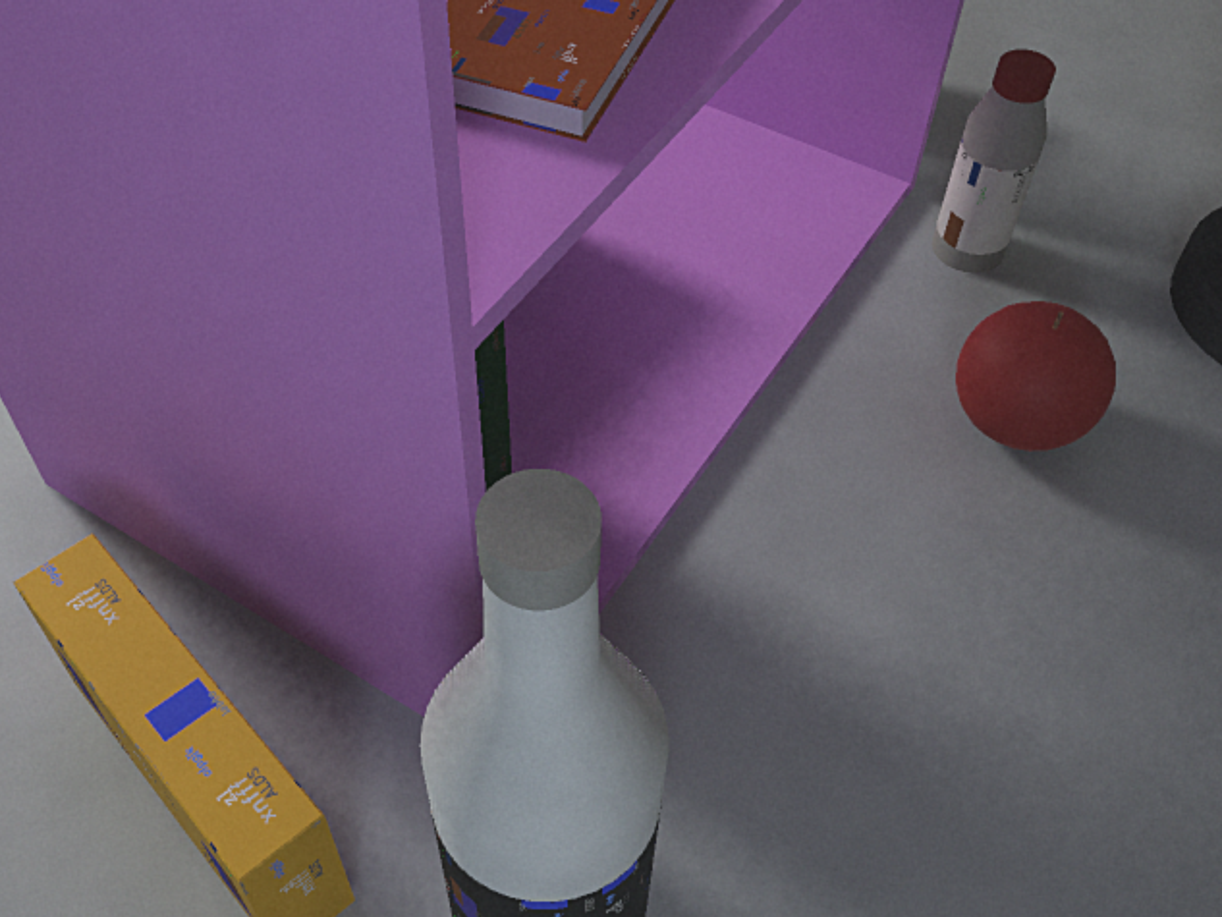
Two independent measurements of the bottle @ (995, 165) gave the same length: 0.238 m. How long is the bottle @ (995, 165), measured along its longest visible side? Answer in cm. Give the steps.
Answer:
Actual span ≈ 23.8 cm (from the question)
So the length is 23.8 cm.
